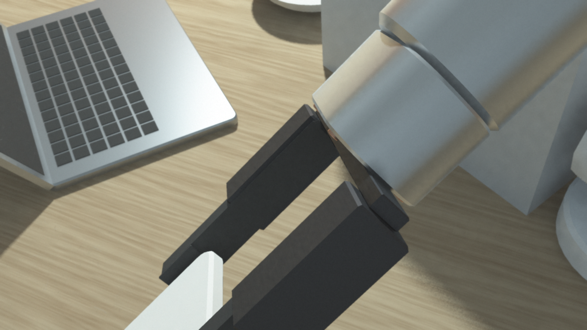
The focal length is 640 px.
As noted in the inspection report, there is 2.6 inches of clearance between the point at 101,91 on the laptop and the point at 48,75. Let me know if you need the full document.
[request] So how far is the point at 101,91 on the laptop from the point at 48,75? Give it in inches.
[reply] I get 2.6 inches.
